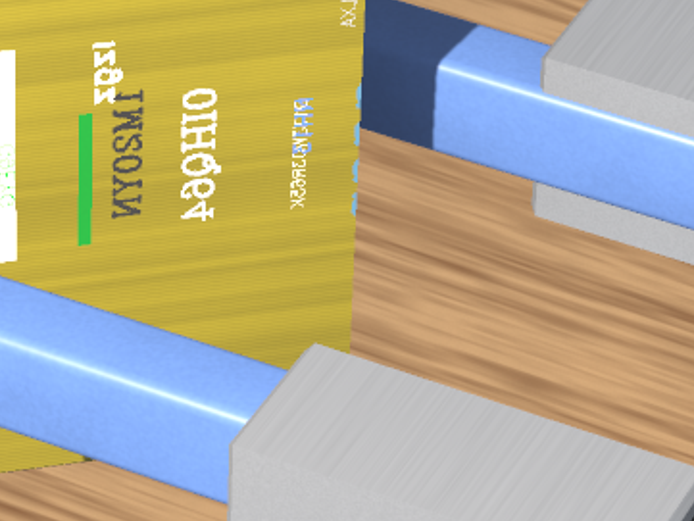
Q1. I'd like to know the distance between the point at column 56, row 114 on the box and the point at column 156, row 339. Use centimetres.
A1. ~3.9 cm

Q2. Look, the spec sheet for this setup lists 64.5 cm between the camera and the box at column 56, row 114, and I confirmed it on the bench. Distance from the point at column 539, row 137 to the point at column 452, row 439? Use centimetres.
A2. ~8 cm

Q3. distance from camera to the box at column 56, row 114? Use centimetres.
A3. 64.5 cm

